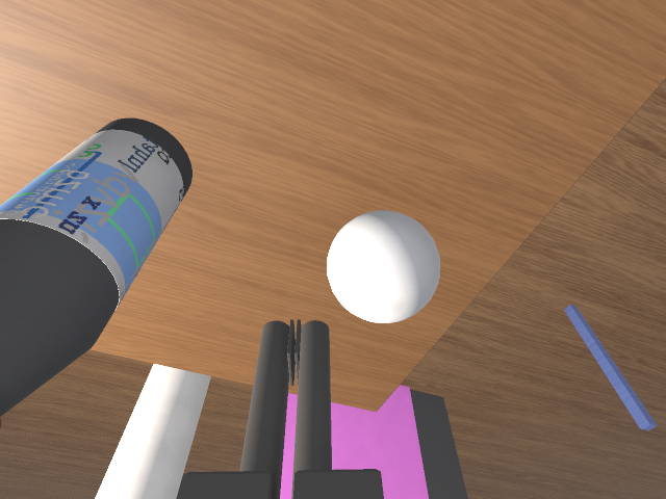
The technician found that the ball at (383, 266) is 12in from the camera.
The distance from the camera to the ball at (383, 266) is 12in.
